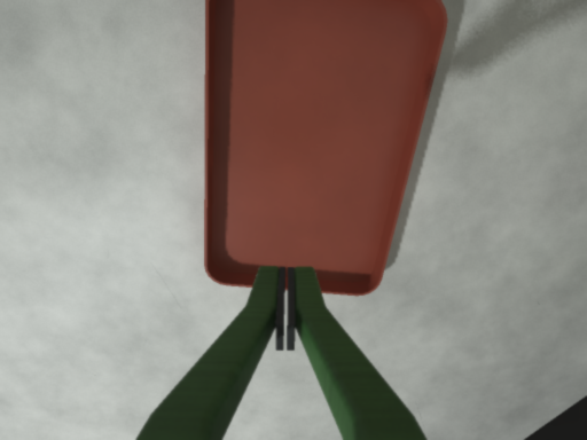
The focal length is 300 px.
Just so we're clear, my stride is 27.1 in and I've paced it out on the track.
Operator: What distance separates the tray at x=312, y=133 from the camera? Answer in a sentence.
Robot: The camera is 8.7 in from the tray at x=312, y=133.
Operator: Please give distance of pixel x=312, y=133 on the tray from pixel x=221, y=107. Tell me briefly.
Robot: Roughly 2.6 in.
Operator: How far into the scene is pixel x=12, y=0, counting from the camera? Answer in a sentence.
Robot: That's 7.5 in.
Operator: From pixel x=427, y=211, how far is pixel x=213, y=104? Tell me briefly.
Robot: approx 7.3 in
